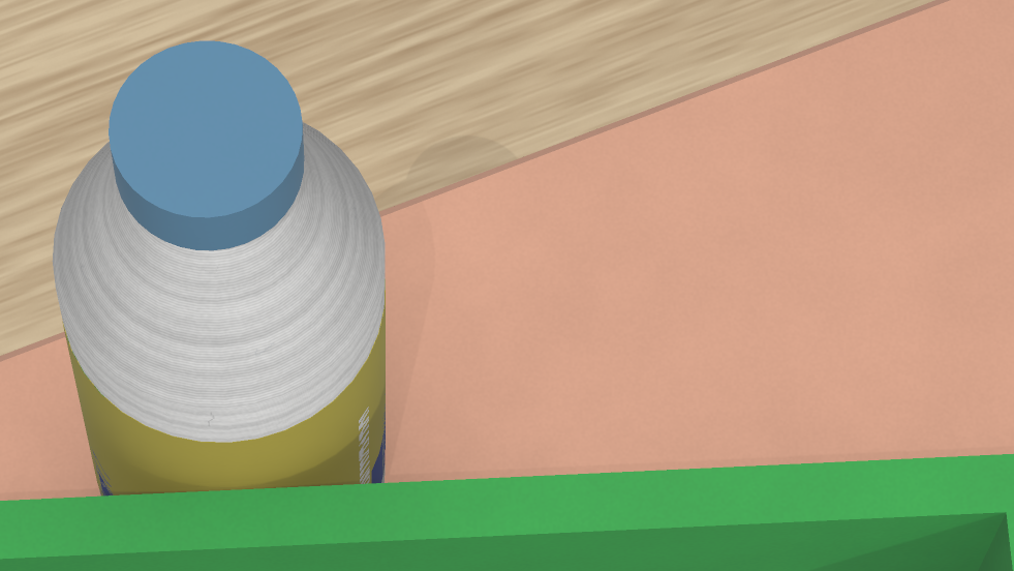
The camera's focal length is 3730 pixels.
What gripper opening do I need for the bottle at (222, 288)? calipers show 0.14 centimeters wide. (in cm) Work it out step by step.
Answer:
0.14 centimeters can't be right, so I'll go by the picture.
Distance from the camera ≈ 61.8 cm
Edges: (54, 272), (384, 257)
Size in pixels = √((384 − 54)² + (272 − 257)²) = 330 px
Physical size = distance from the camera × size in pixels ÷ focal length = 61.8 × 330 ÷ 3730 = 5.5 cm
